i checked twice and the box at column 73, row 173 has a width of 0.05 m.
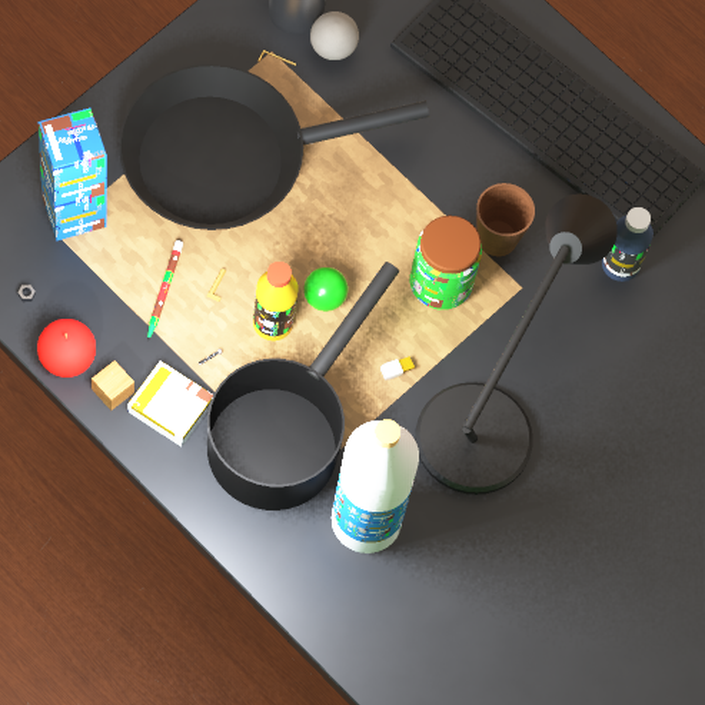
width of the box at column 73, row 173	0.05 m.
